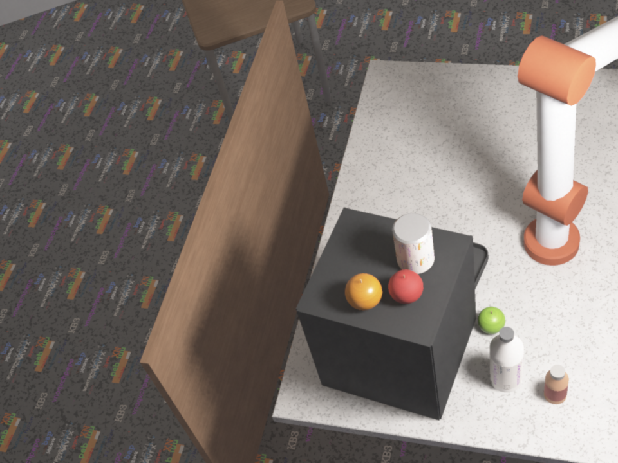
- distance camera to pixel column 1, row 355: 3.1 m
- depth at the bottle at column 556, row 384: 1.9 m
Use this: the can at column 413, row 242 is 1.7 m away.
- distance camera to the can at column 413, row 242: 1.7 m
